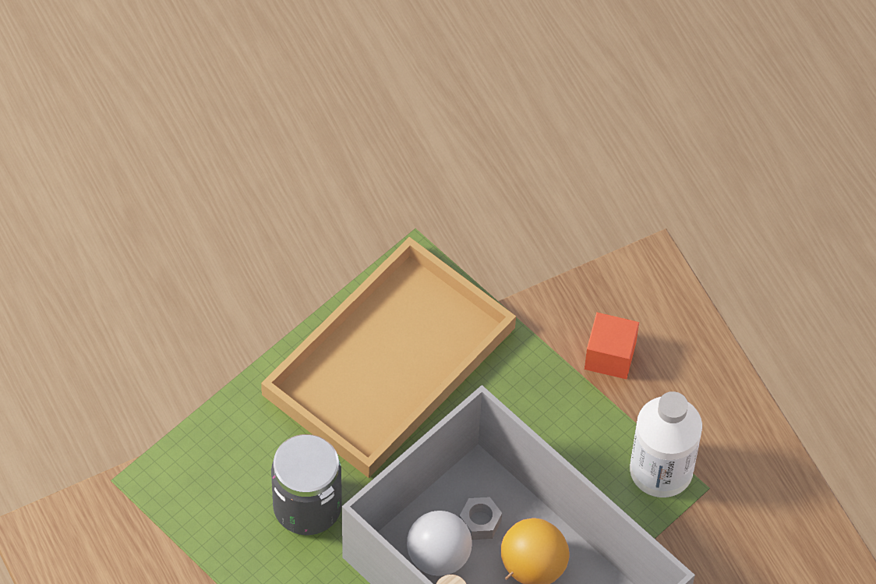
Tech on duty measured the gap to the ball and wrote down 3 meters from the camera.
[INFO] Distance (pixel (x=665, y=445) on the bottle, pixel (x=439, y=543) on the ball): 0.2 meters
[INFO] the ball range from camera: 3 meters
